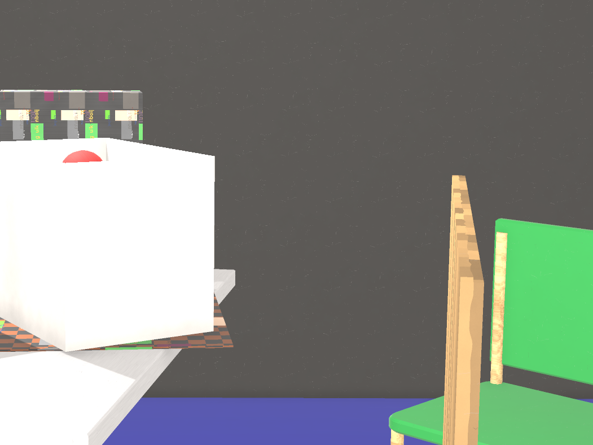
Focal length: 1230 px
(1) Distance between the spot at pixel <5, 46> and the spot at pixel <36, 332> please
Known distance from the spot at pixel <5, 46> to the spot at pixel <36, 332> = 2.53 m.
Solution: 2.53 m
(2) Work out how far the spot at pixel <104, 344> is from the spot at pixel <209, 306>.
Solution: 0.13 m
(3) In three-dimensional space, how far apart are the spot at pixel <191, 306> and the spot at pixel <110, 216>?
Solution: 0.15 m
